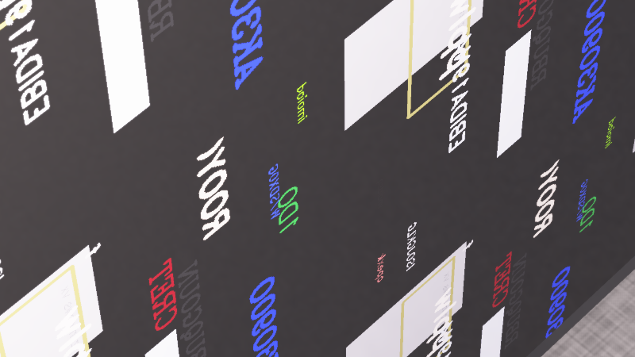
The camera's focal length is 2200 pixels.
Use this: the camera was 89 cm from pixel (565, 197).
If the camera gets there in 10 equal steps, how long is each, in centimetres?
8.9 cm.
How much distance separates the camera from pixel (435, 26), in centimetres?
71.4 cm.
